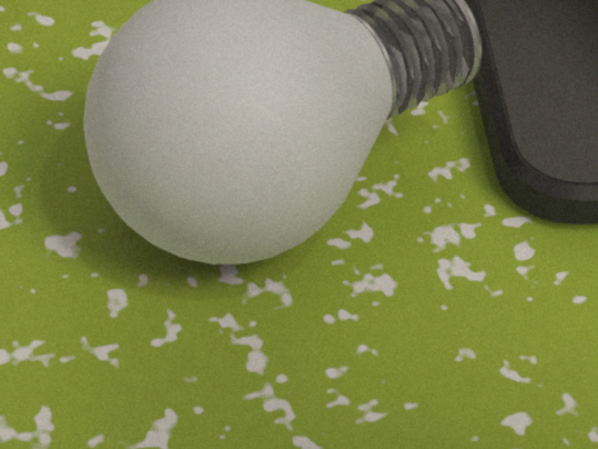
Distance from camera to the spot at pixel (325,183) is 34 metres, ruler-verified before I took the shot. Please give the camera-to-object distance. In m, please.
I think there's been a mix-up: it looks like 0.249 metres, not 34 metres.

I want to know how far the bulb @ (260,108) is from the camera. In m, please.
0.242 metres.

